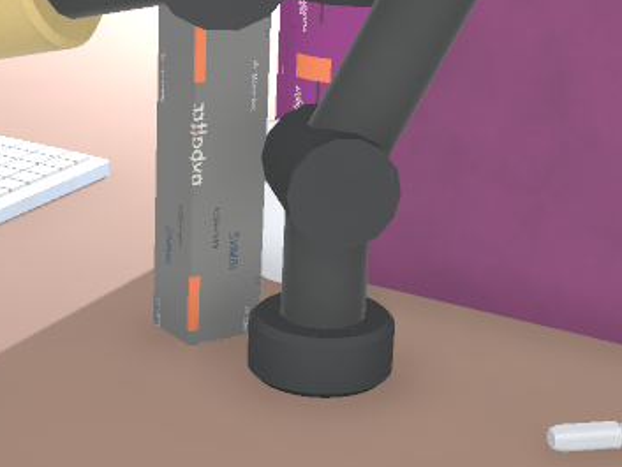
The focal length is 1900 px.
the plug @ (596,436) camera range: 97.5 cm.
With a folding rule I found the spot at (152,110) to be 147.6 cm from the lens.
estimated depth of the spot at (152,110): 147.6 cm.
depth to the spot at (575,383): 102.1 cm.
